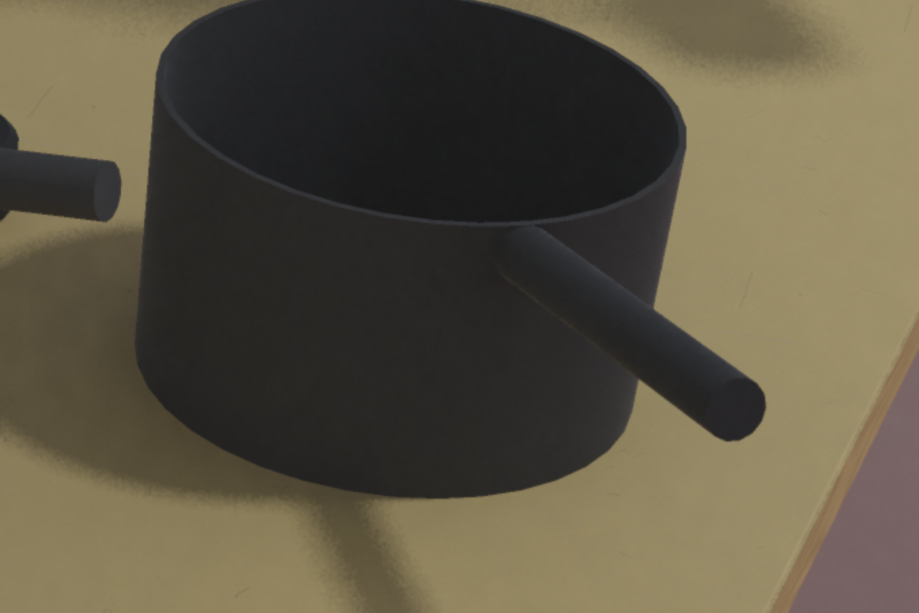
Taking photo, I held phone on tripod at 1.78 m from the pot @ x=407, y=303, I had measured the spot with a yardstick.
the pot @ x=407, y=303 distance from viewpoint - 1.78 m.
